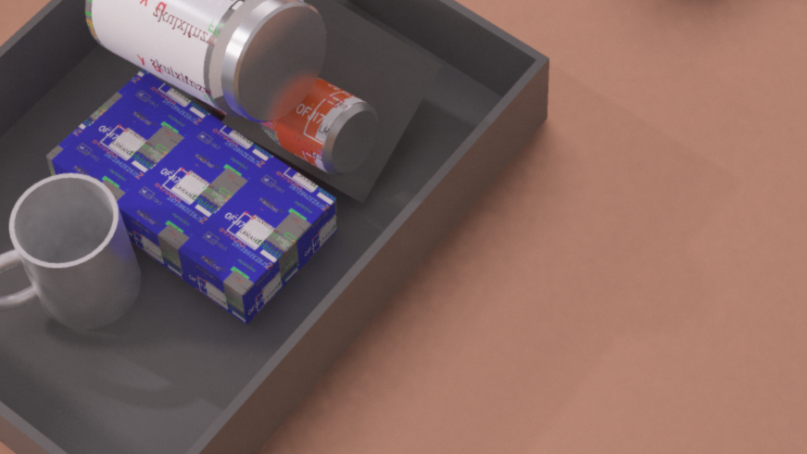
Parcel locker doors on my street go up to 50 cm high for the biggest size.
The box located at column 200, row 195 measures 9.9 cm across.
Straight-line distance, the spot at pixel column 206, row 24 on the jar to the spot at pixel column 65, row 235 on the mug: 18.4 cm.
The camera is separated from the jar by 113.7 cm.
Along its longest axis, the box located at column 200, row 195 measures 17.8 cm.
